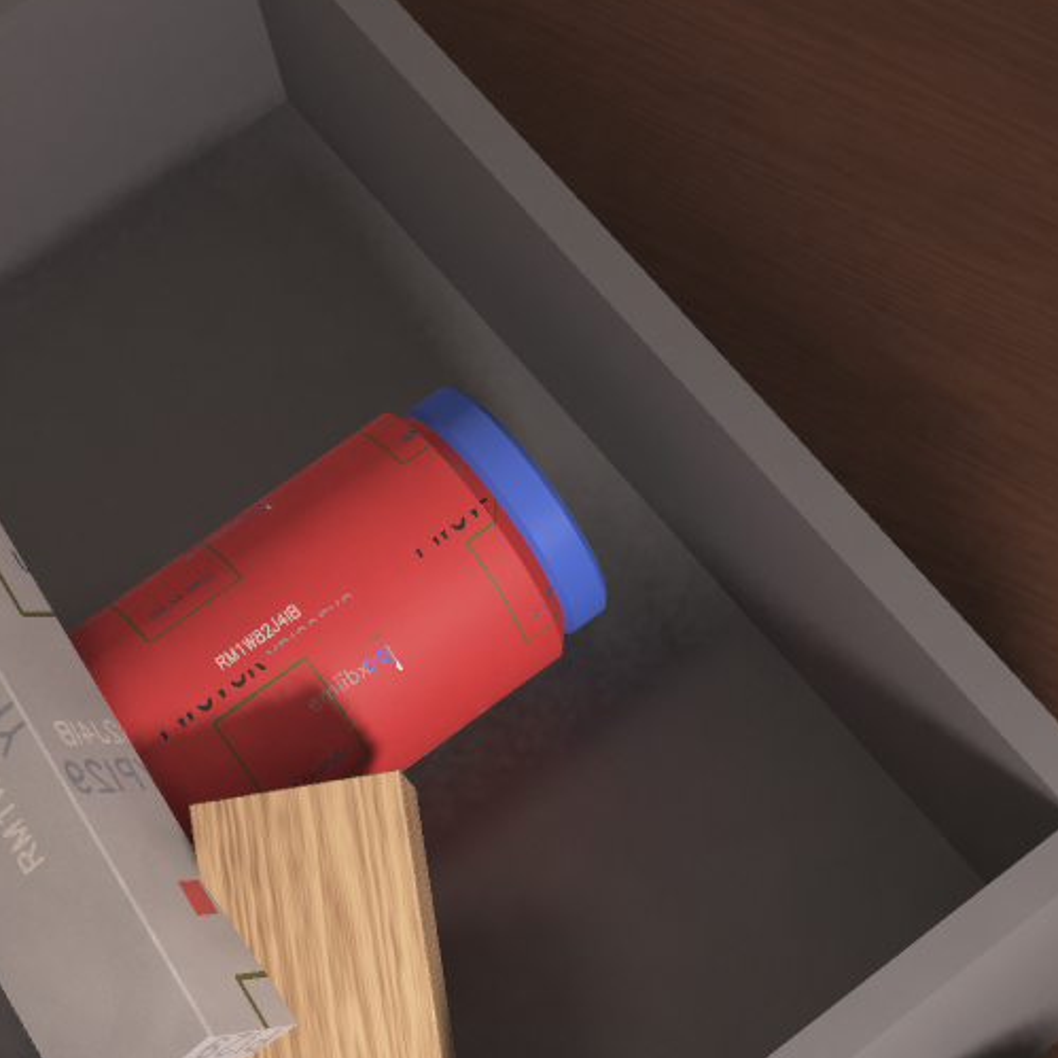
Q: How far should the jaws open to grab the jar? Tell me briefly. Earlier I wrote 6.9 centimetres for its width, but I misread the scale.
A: Just about 8.2 centimetres.
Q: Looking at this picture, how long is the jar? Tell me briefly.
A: Maybe 13.2 centimetres.
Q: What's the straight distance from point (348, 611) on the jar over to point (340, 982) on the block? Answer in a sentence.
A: It comes to 10.8 centimetres.
